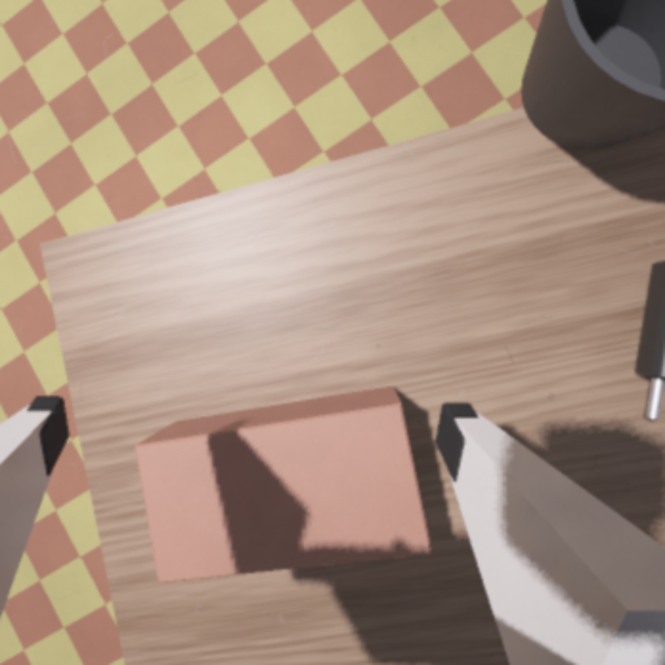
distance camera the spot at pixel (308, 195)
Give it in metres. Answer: The camera is 0.252 metres from the spot at pixel (308, 195).
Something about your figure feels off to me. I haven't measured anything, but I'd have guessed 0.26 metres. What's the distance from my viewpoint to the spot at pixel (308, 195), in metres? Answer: That's 0.252 metres.
